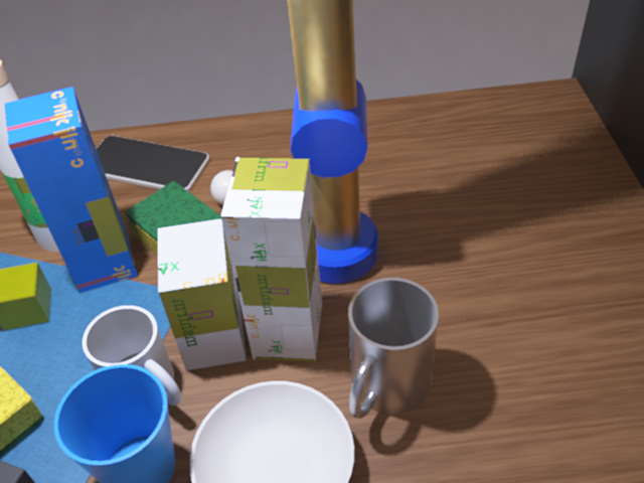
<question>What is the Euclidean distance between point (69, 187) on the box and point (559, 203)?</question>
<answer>about 54.1 centimetres</answer>
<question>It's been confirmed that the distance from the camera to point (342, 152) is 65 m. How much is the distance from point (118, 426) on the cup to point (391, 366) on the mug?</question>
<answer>about 25.1 centimetres</answer>
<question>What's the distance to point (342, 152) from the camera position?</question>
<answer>I think there's been a mix-up: it looks like 65 centimetres, not 65 m.</answer>
